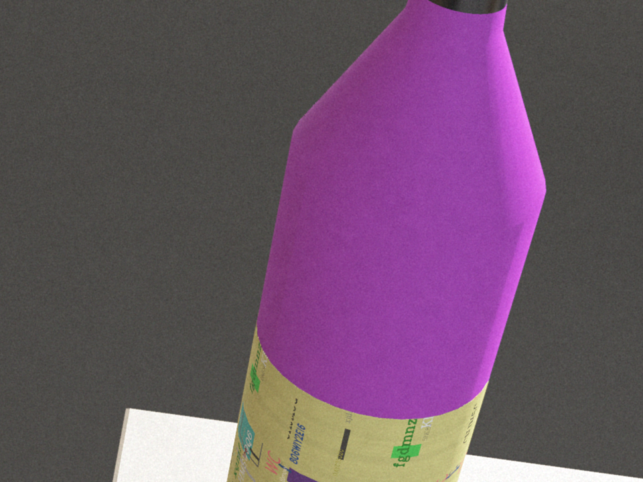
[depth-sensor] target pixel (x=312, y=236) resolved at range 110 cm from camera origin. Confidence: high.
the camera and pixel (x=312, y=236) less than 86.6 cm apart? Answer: nope
